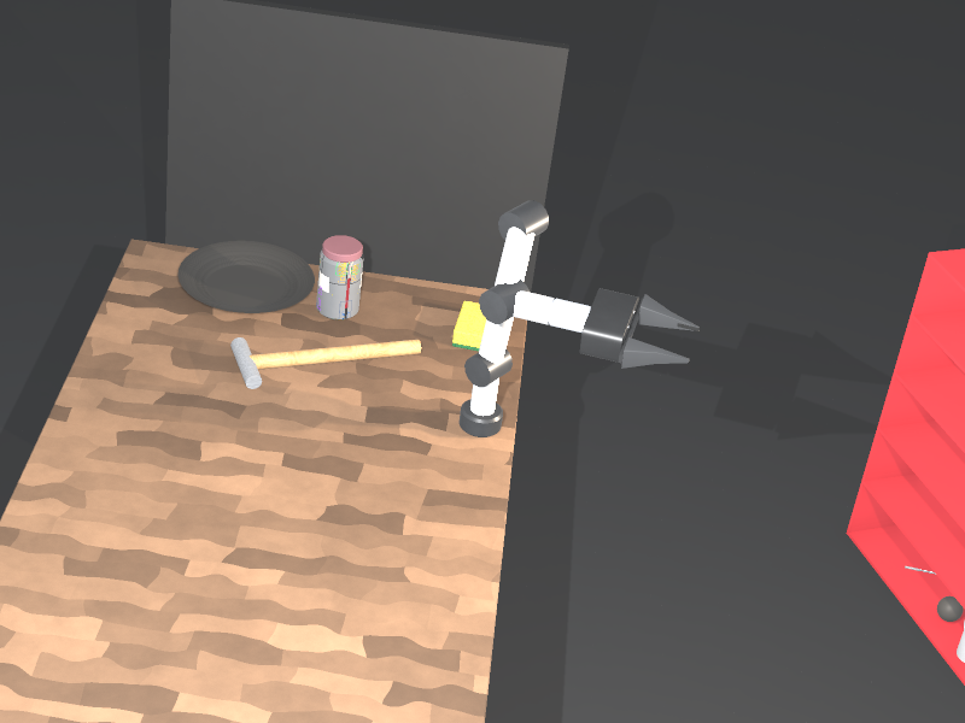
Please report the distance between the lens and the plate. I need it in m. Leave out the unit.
3.26

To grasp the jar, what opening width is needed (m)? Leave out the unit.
0.07

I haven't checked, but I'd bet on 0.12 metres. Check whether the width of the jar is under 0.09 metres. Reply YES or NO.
YES.

